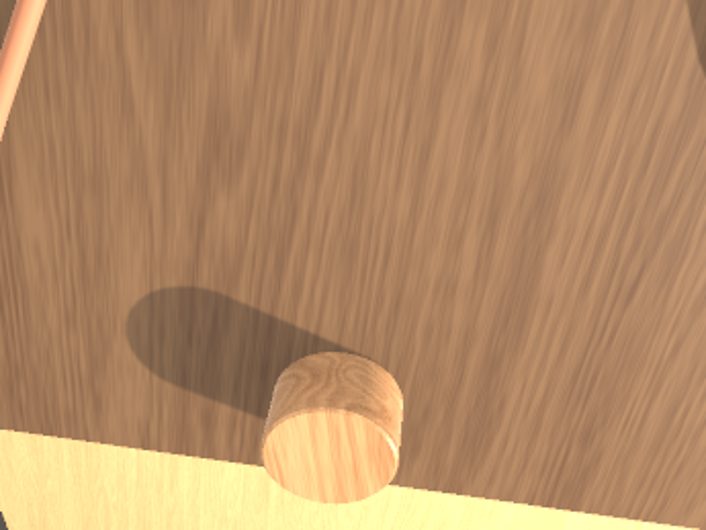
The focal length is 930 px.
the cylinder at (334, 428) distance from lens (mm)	237
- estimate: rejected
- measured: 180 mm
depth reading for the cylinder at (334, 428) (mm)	180
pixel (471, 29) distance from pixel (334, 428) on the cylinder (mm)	79
